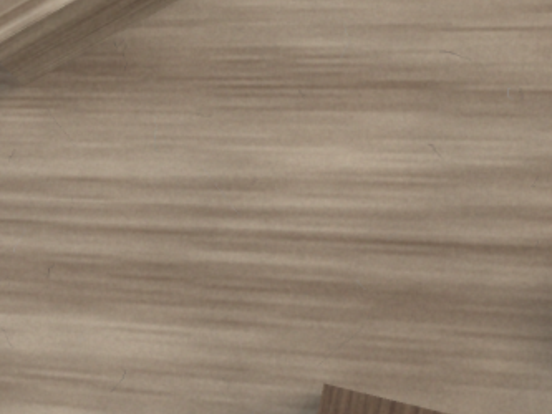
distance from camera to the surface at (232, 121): 26.5 cm
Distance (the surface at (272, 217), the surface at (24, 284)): 9 cm
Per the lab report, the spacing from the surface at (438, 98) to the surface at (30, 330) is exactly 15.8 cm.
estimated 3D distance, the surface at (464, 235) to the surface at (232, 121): 8.5 cm
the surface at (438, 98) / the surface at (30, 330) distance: 15.8 cm
